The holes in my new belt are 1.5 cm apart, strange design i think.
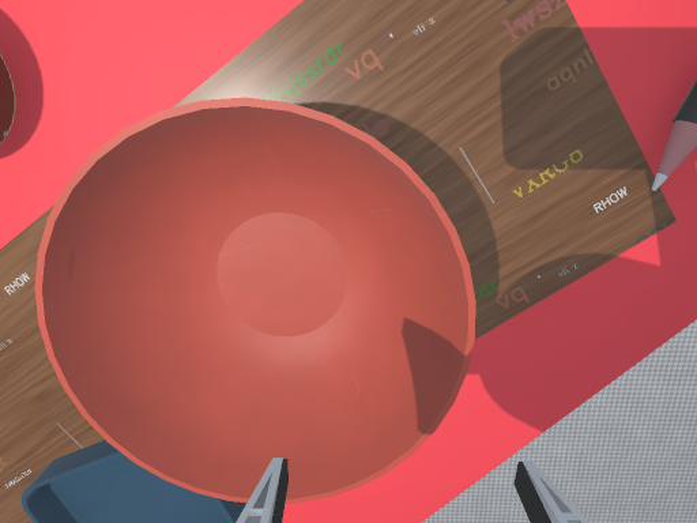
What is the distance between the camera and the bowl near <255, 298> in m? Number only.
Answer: 0.259
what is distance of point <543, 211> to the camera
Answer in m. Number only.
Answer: 0.244
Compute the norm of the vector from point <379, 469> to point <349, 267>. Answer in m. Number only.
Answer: 0.105
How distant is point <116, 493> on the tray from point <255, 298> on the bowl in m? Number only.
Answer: 0.18
